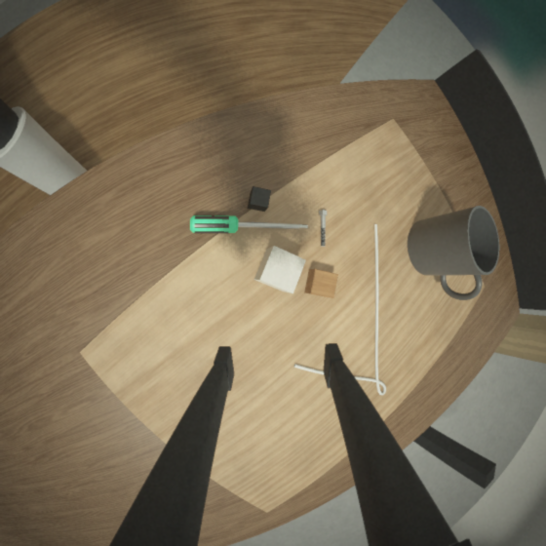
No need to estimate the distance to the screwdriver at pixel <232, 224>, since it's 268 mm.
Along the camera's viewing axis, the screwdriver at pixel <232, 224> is 268 mm out.
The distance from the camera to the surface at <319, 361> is 309 mm.
